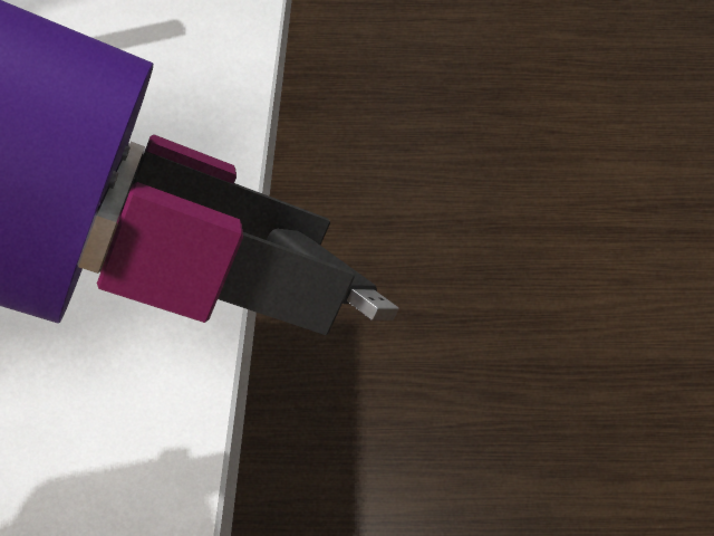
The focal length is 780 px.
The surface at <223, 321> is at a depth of 36.5 centimeters.
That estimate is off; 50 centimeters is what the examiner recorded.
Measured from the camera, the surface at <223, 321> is 50 centimeters away.
